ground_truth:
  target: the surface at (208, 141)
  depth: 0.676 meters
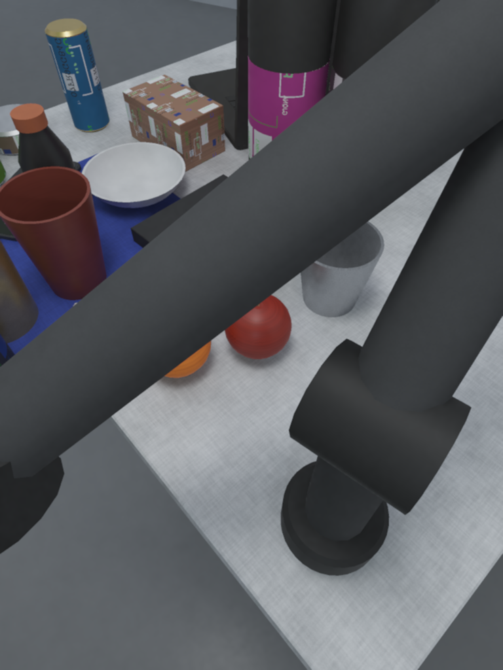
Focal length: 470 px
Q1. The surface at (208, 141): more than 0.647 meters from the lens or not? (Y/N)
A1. Y

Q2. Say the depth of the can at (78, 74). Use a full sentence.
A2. The camera sees the can at (78, 74) at a depth of 0.671 meters.

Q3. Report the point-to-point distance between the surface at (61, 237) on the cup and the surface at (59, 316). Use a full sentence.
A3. Taking depth into account, the surface at (61, 237) on the cup and the surface at (59, 316) are 0.103 meters apart.

